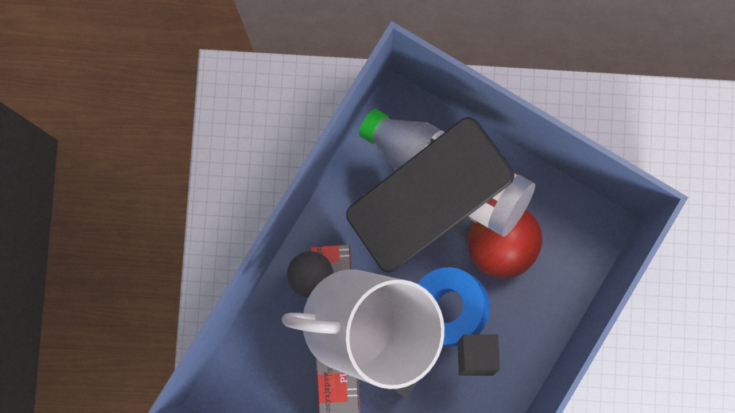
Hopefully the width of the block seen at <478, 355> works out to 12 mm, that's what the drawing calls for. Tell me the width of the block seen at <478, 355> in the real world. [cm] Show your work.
Depth ~ 114.3 cm
Opposite edges: (458, 355), (498, 355)
Apparent size = 498 - 458 = 40 px
Focal length ~ 1290 px
Real size = depth * apparent size / focal length = 114.3 * 40 / 1290 = 3.5 cm
